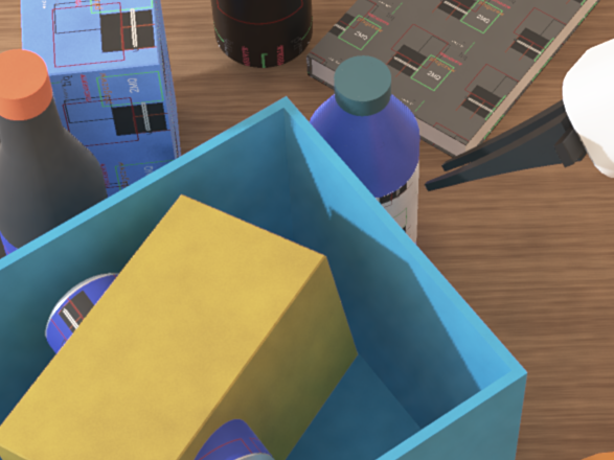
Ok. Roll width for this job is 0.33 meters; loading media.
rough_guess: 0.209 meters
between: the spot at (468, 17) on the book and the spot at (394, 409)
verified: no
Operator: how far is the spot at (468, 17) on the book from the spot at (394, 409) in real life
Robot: Roughly 0.274 meters.
